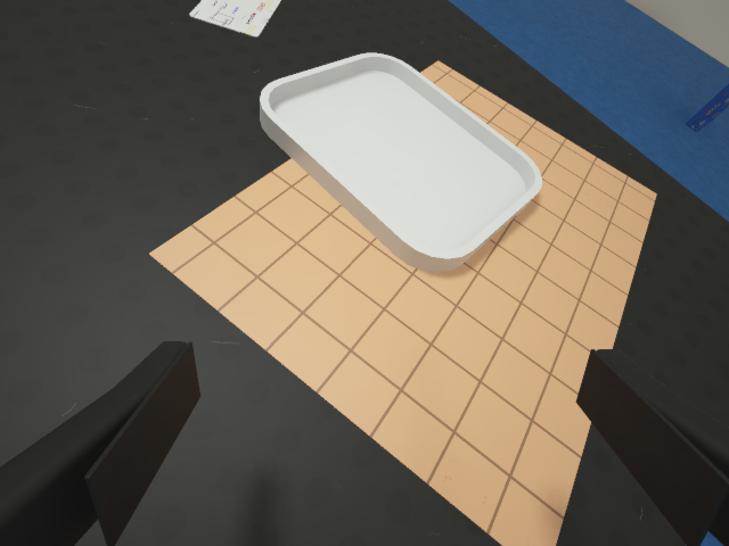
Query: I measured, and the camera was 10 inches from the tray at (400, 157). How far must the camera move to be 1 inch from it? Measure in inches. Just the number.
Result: 9
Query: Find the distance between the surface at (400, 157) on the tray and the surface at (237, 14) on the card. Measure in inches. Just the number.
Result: 7
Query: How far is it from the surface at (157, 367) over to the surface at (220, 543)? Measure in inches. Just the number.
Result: 3
